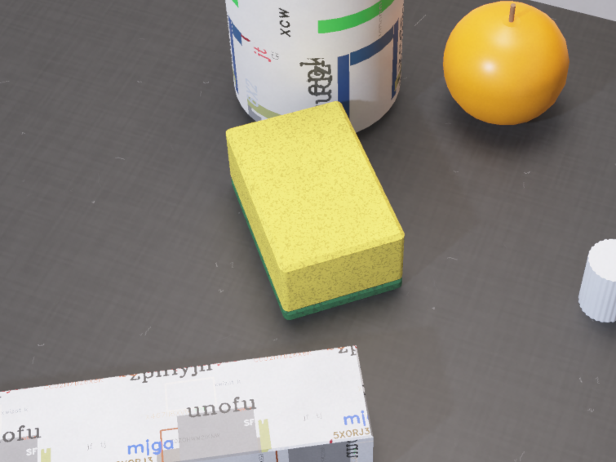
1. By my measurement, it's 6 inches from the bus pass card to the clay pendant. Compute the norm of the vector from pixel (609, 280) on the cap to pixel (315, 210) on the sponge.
Approx. 5.2 inches.
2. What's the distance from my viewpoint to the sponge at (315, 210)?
Approx. 22.6 inches.
